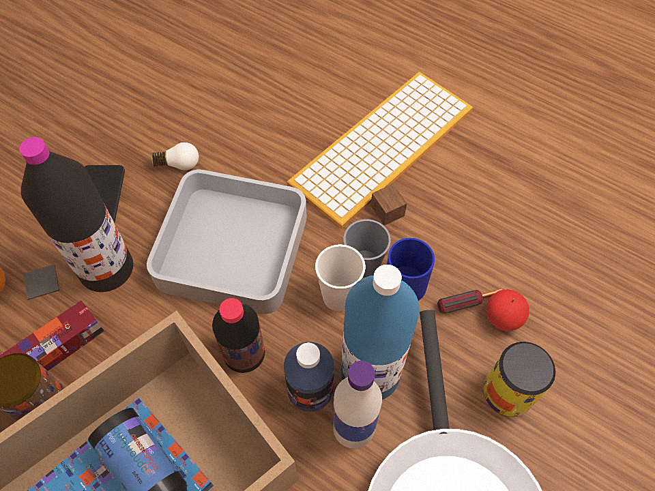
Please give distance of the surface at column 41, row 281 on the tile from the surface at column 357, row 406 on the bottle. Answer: 574 millimeters
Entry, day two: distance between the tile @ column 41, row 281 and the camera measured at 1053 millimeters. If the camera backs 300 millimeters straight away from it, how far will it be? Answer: 1353 millimeters
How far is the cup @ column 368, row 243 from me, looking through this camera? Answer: 1065 millimeters
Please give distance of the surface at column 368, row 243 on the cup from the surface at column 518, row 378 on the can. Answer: 326 millimeters
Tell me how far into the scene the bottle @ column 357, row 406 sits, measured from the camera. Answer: 788 millimeters
